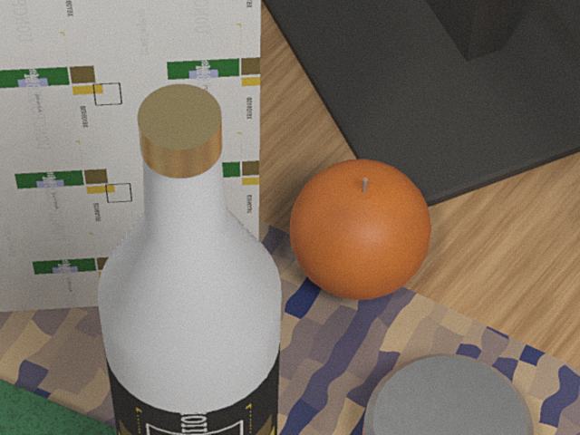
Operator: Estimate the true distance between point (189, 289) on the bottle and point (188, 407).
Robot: 2.7 in.
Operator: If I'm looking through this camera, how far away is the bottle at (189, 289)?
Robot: 24.4 in.
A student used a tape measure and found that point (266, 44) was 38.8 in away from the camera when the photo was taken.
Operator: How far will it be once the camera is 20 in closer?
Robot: 18.8 in.
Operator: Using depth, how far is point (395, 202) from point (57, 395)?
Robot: 8 in.
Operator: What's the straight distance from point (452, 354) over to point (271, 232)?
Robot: 5.5 in.
